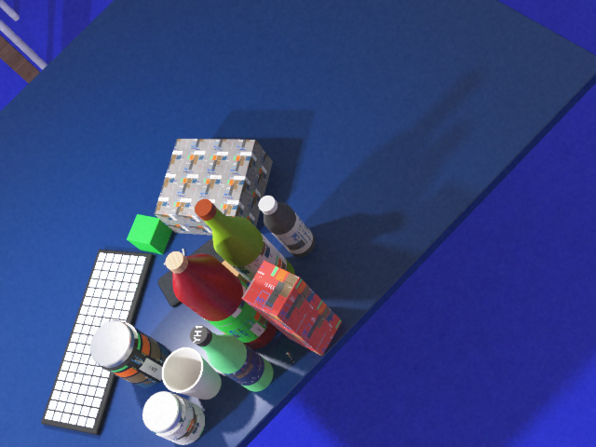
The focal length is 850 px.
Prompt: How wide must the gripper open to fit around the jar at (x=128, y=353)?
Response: 0.08 m

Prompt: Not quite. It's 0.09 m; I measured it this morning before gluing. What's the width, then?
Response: 0.09 m

